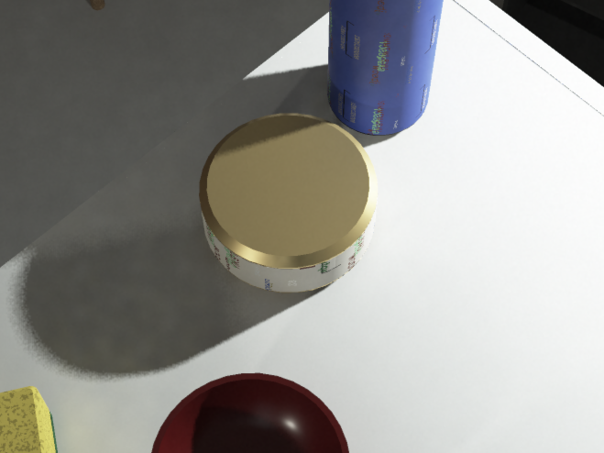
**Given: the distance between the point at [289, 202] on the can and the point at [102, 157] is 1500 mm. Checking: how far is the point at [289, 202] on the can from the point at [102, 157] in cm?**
150 centimetres

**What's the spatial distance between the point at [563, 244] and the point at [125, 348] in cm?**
18.7 centimetres

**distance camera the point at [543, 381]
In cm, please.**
47.4 centimetres

